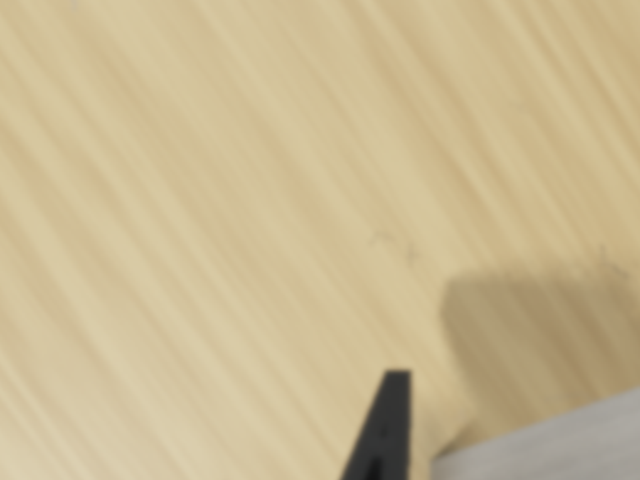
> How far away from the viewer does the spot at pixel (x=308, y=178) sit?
6.4 inches.
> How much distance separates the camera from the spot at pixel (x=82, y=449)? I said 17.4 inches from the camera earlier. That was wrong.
6.8 inches.
